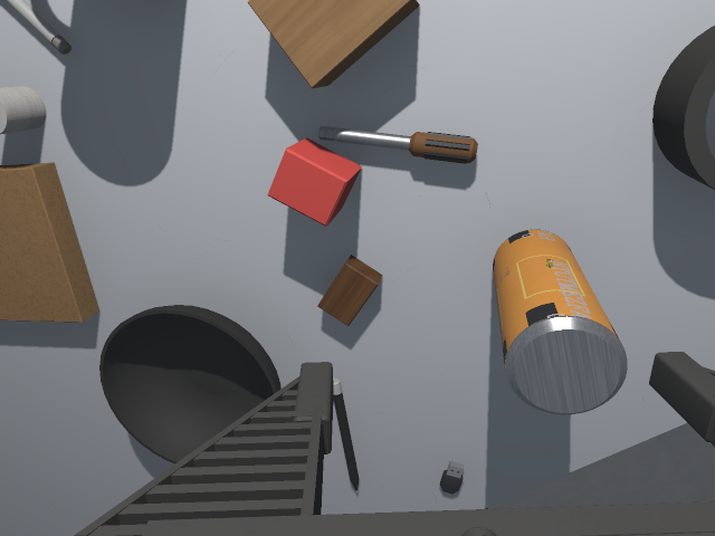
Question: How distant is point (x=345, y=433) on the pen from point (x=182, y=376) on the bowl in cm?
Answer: 15.4

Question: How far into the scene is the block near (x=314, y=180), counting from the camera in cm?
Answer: 30.8

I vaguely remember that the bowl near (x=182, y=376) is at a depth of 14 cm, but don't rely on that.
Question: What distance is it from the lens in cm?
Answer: 44.6

